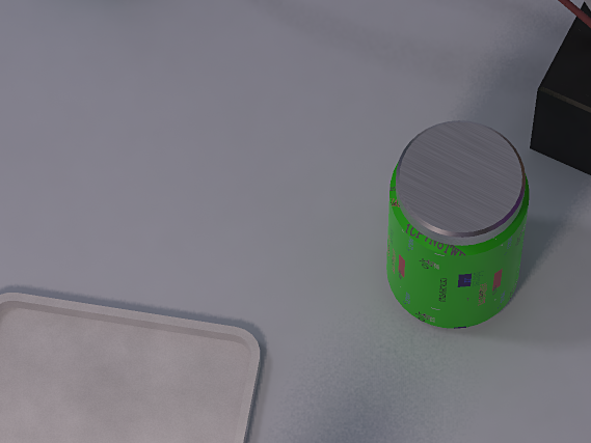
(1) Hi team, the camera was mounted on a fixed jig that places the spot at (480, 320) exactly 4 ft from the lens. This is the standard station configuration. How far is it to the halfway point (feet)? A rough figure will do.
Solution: 2
